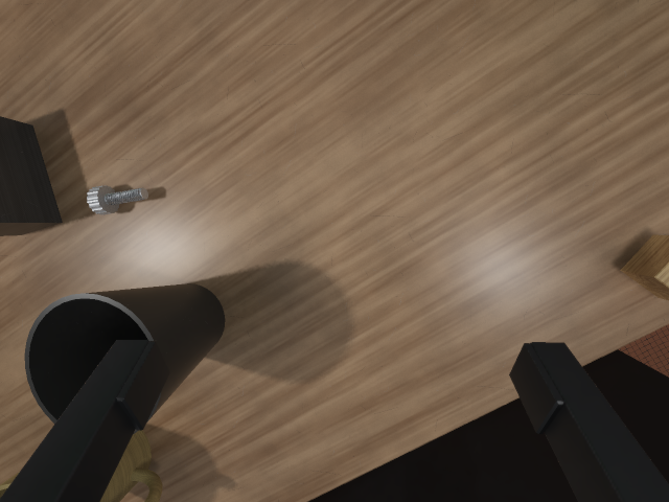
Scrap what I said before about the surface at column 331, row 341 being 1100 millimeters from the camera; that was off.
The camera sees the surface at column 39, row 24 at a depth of 298 millimeters.
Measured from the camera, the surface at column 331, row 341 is 286 millimeters away.
